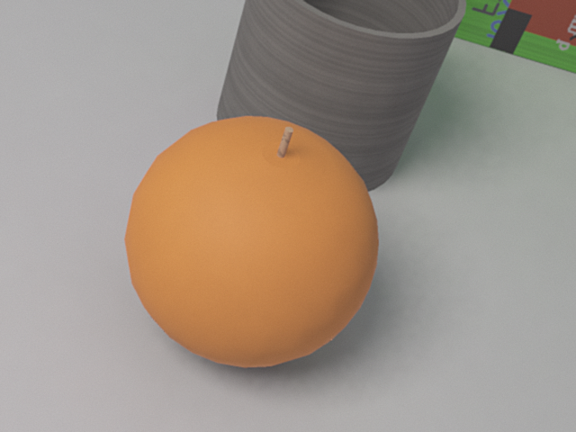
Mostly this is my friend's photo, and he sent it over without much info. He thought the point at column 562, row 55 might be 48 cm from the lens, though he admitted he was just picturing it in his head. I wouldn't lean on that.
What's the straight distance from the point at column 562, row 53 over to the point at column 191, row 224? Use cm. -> The vector from the point at column 562, row 53 to the point at column 191, row 224 has a length of 30.5 cm.
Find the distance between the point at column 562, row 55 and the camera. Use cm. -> The camera sees the point at column 562, row 55 at a depth of 51.5 cm.
